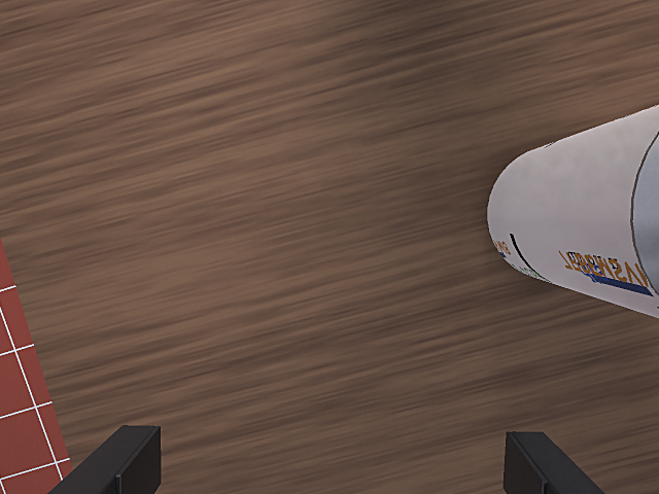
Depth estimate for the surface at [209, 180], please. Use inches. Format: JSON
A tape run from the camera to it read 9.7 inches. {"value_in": 9.7}
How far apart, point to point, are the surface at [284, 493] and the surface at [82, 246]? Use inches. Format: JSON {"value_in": 7}
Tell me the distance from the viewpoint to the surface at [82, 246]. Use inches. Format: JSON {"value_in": 9.9}
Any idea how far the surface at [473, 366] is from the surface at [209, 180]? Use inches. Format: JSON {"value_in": 7}
